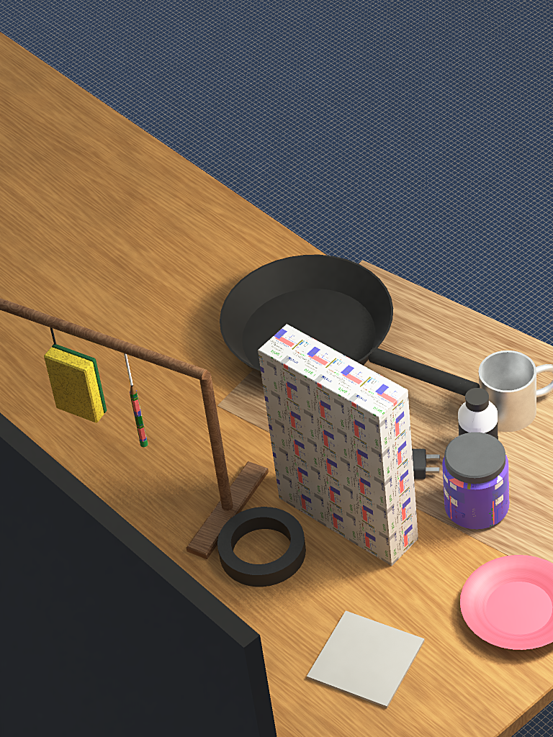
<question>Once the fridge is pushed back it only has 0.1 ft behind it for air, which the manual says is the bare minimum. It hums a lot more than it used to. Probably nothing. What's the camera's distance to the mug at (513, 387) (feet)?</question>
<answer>Approximately 9.1 ft.</answer>
